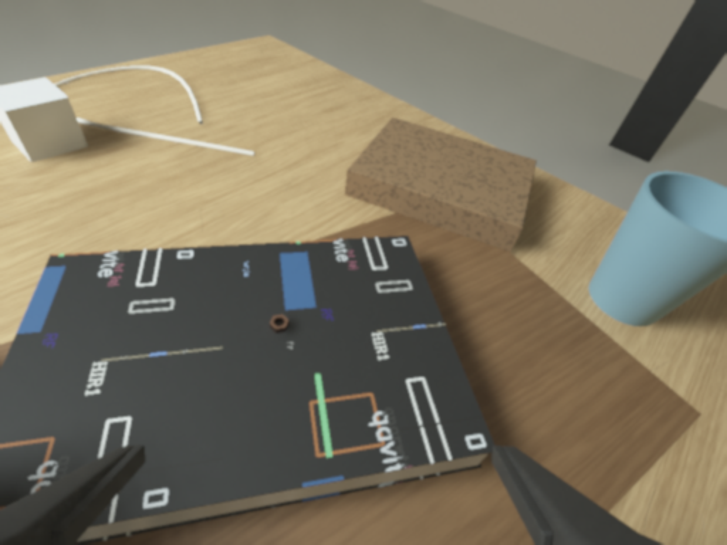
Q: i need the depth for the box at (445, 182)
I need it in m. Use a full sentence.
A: The camera sees the box at (445, 182) at a depth of 0.37 meters.
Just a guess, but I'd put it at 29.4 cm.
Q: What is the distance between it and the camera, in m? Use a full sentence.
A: Relative to the camera, the box at (445, 182) sits at a depth of 0.37 meters.
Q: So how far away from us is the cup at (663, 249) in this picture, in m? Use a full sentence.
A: The z-distance from the camera to the cup at (663, 249) is 0.263 meters.
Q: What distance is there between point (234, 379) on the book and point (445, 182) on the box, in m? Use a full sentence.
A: The segment joining point (234, 379) on the book and point (445, 182) on the box has a length of 0.249 meters.
